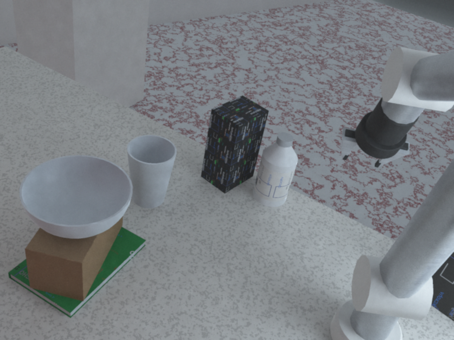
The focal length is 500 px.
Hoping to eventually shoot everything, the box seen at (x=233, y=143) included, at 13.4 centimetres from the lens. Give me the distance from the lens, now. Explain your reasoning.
Physical span ≈ 19.1 cm
Opposite edges: (220, 190), (243, 96)
Span in the image = √((243 − 220)² + (190 − 96)²) = 97 px
Distance from the camera = focal length × physical span / span in the image = 500 × 19.1 / 97 = 98.5 cm
